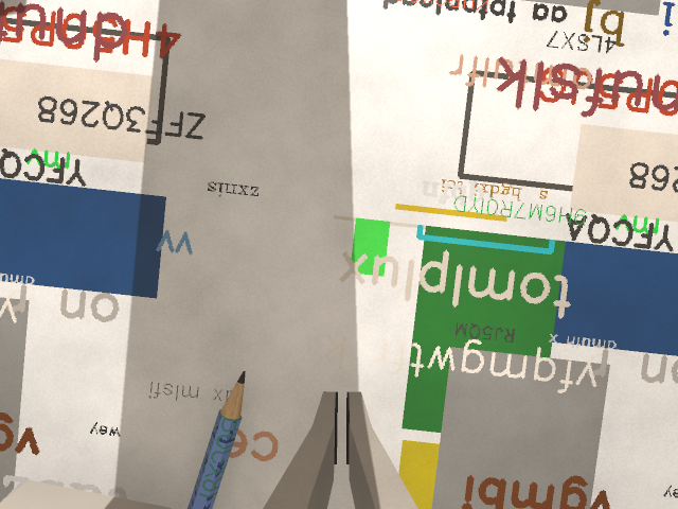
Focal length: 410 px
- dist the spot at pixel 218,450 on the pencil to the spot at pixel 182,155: 120 millimeters
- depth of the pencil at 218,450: 163 millimeters
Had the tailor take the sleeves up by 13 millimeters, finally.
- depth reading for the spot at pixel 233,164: 168 millimeters
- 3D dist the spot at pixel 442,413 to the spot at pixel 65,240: 173 millimeters
